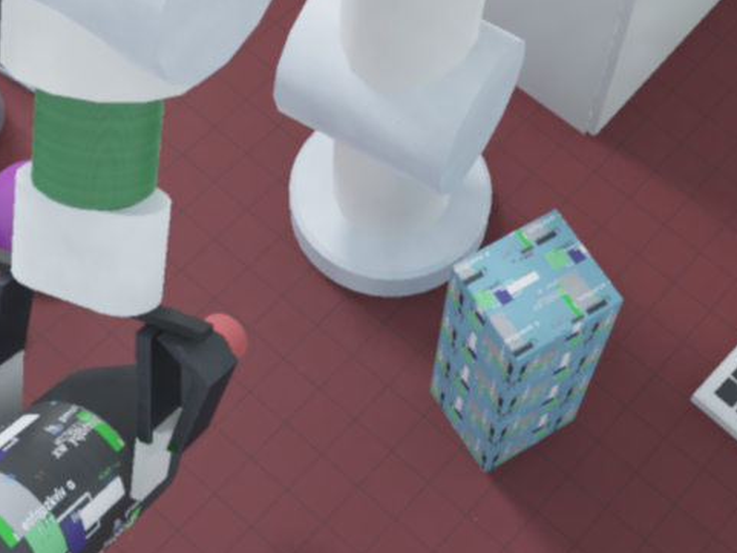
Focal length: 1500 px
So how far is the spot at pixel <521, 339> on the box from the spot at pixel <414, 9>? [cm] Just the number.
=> 19.1
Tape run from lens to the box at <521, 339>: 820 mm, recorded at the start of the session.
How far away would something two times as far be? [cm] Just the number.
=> 164
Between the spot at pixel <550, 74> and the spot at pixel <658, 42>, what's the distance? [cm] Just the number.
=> 8.3
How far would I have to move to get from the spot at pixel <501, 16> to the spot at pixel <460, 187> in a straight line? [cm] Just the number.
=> 13.1
